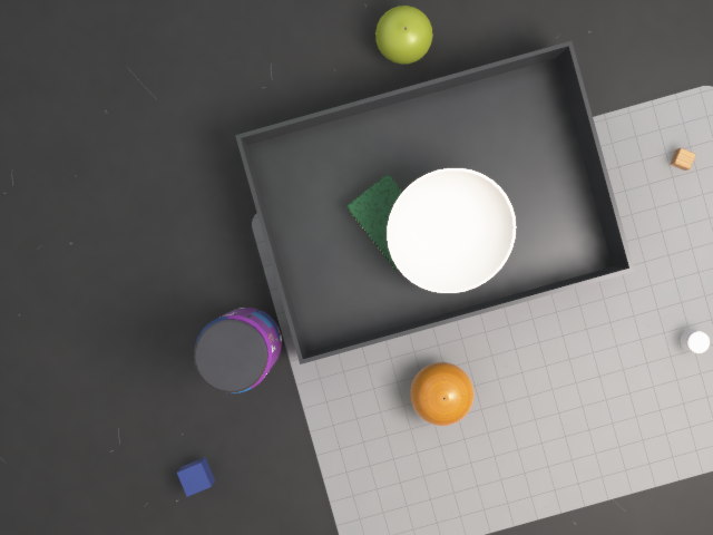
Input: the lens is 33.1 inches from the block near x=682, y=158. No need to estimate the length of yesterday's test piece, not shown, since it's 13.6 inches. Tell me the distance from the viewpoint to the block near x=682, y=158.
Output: 33.1 inches from the camera.
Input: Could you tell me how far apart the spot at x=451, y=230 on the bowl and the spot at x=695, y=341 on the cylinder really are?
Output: I get 9.1 inches.
